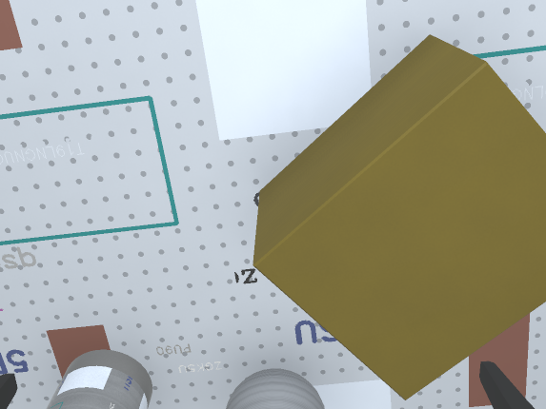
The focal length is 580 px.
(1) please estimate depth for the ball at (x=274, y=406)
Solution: 29.6 centimetres.
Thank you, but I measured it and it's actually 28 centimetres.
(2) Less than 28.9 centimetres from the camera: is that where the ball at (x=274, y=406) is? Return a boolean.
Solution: True
